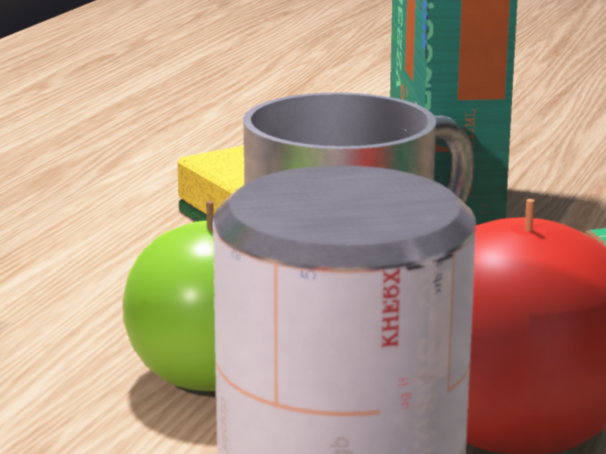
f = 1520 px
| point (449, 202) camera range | 15in |
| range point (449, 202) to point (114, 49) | 26in |
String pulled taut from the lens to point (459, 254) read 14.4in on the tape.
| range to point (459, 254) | 14.4in |
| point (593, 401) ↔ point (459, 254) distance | 5.1in |
